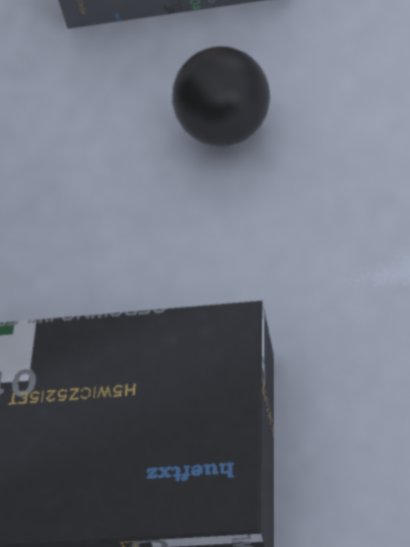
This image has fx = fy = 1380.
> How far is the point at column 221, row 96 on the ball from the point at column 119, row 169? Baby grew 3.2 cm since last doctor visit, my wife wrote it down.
approx. 4.7 cm
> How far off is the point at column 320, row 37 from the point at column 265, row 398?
approx. 16.5 cm
